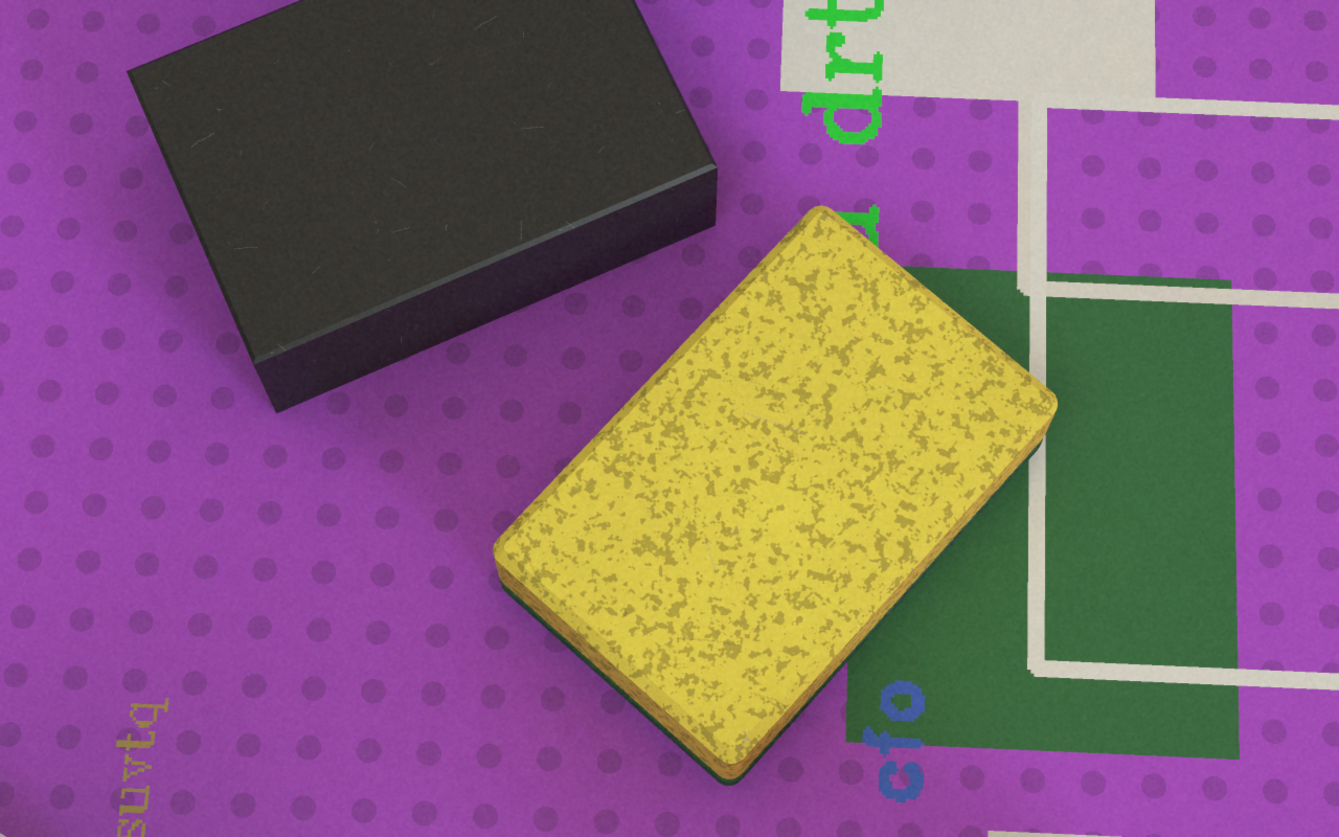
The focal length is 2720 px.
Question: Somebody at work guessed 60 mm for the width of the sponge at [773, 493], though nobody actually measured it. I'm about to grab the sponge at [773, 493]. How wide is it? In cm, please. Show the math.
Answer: Distance from the camera ≈ 47.0 cm
Edges: (651, 377), (900, 601)
Apparent size = sqrt((900 - 651)^2 + (601 - 377)^2) = 335 px
Physical size = distance from the camera * apparent size / focal length = 47.0 * 335 / 2720 = 5.8 cm
